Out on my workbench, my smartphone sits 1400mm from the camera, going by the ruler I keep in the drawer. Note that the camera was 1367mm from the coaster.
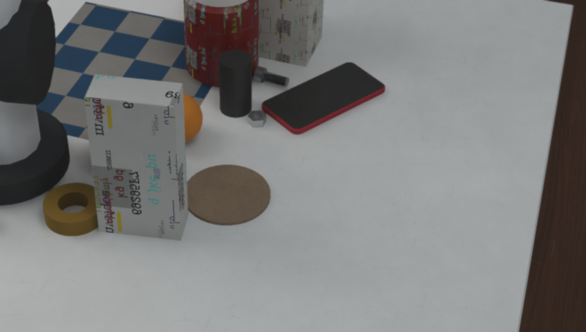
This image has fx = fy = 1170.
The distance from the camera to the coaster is 1367mm.
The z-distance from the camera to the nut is 1467mm.
